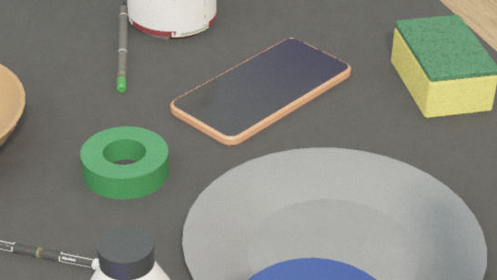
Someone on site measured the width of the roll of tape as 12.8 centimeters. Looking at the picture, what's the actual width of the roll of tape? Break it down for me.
Actual size ≈ 12.8 cm (from the question)
No estimate is needed, so the answer is 12.8 cm.
